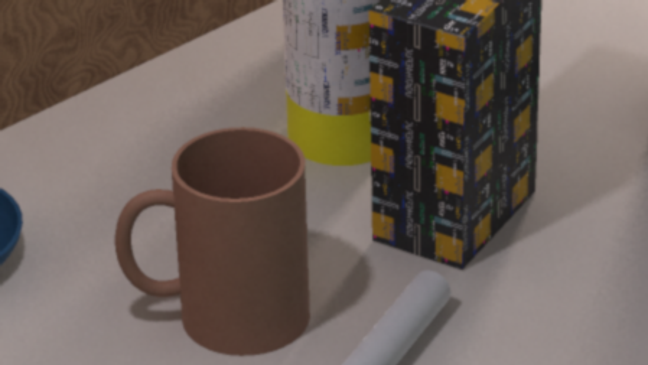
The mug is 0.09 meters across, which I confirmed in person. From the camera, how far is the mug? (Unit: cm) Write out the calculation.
Physical size = 9.0 cm, as given
Edge pixels: (115, 245), (306, 239)
Size in the image = √((306 - 115)² + (245 - 239)²) = 191 px
Focal length ≈ 2620 px
Distance from the camera = focal length · physical size / size in the image = 2620 · 9.0 / 191 = 123.5 cm
